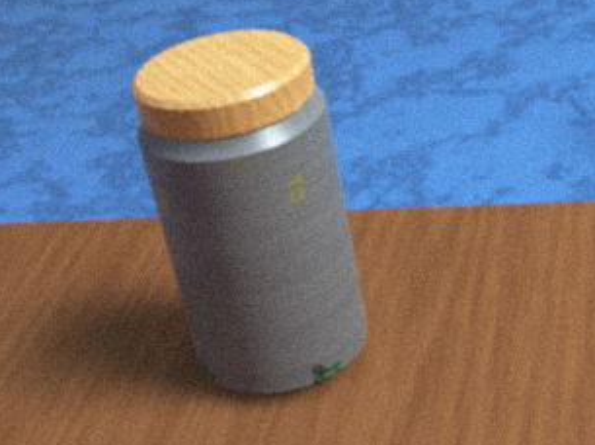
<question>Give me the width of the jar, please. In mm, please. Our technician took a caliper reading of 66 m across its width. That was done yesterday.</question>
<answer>66 m can't be right. It looks like about 66 mm.</answer>
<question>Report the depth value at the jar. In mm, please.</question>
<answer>428 mm</answer>
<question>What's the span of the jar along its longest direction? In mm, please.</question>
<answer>134 mm</answer>
